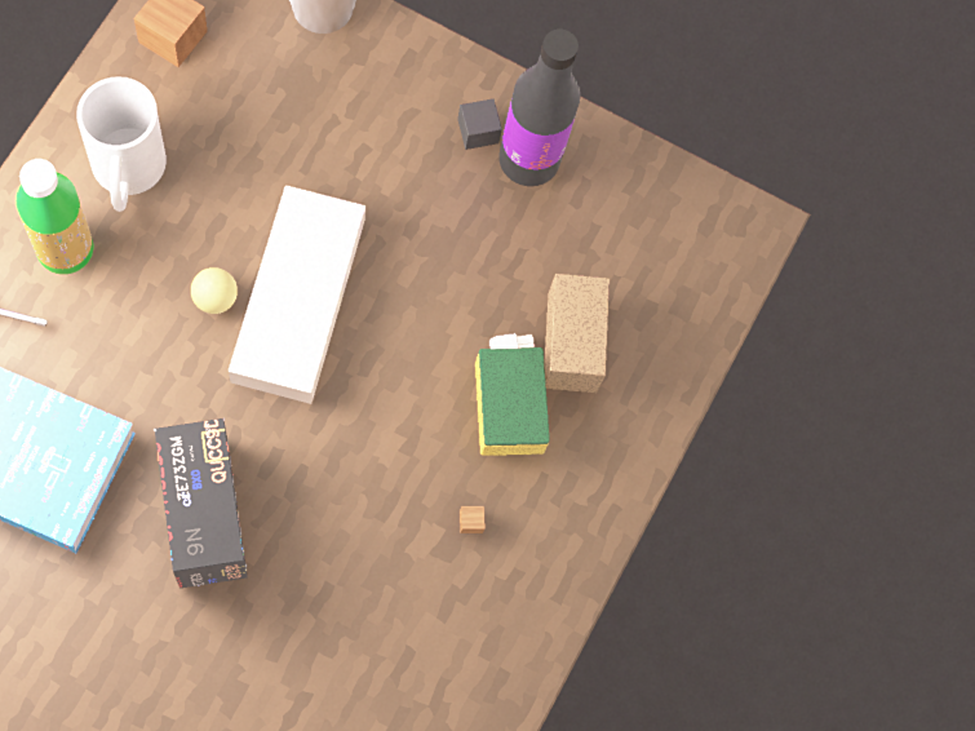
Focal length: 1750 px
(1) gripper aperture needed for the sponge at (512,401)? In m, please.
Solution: Around 0.06 m across.
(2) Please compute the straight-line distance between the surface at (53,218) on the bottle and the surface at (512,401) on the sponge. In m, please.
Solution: Looks like 0.44 m.
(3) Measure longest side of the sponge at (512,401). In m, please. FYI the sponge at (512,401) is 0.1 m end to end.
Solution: 0.1 m, as you mentioned.
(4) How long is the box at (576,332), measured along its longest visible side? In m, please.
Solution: It's 0.11 m long.
